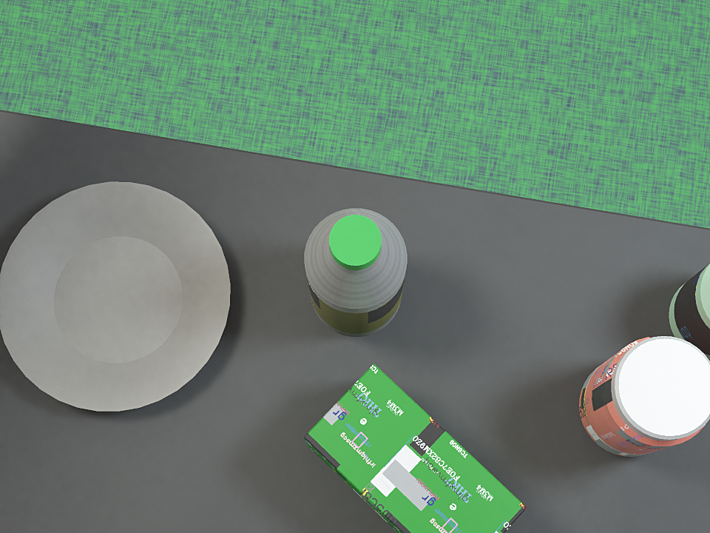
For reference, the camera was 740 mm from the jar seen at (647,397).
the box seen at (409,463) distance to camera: 775 mm
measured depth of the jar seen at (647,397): 740 mm
